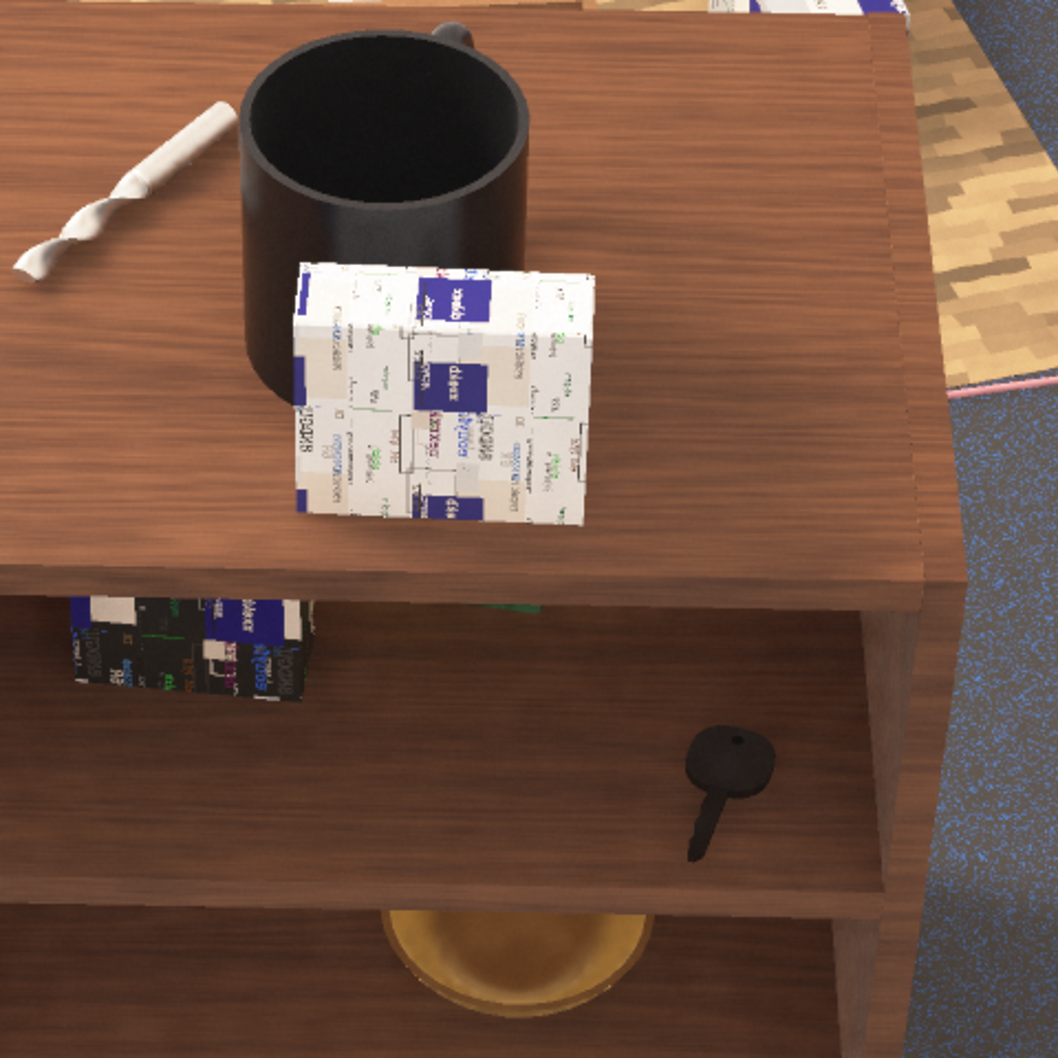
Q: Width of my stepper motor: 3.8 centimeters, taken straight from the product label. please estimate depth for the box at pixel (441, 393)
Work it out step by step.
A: Actual size ≈ 8.1 cm
Endpoints: (295, 387), (586, 400)
Apparent size = √((586 − 295)² + (400 − 387)²) = 291 px
Focal length ≈ 4200 px
Depth = focal length × actual size / apparent size = 4200 × 8.1 / 291 = 116.9 cm
